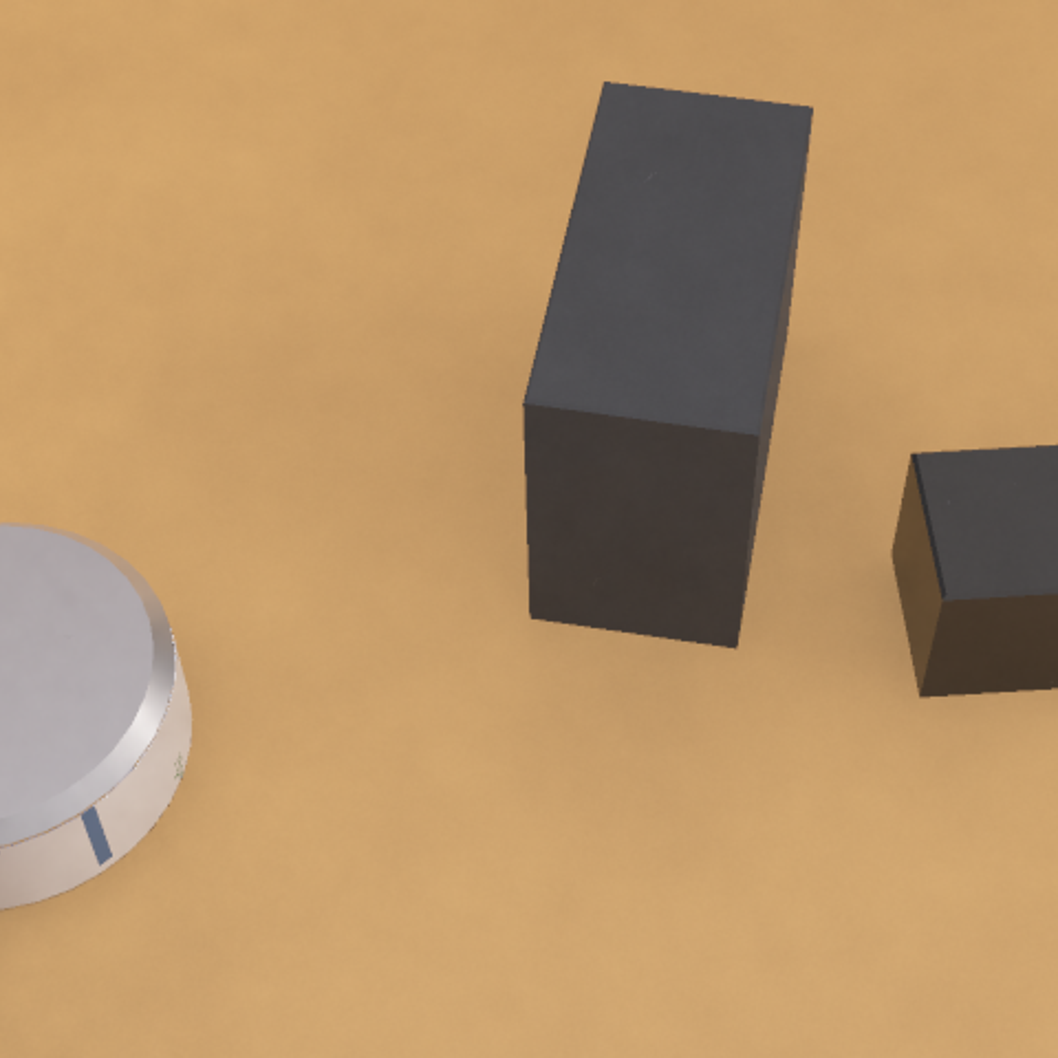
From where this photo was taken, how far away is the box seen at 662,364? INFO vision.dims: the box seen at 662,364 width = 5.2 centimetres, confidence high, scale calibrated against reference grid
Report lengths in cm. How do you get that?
True size = 5.2 cm (from the question)
Endpoints: (539, 342), (779, 379)
Apparent size = sqrt((779 - 539)^2 + (379 - 342)^2) = 243 px
Focal length: about 2170 px
Depth = focal length * true size / apparent size = 2170 * 5.2 / 243 = 46.4 cm
